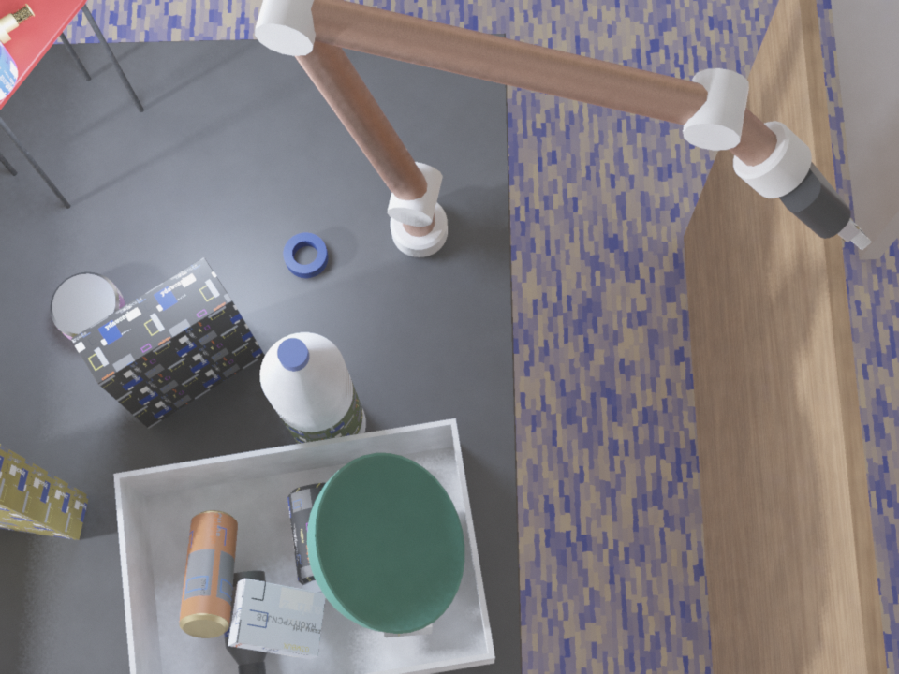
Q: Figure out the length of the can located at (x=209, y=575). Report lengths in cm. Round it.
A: 14 centimeters
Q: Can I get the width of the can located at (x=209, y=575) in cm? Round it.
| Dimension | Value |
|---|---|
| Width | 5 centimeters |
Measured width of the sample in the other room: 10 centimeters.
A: 5 centimeters
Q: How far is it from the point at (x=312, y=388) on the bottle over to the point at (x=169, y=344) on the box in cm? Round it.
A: 19 centimeters
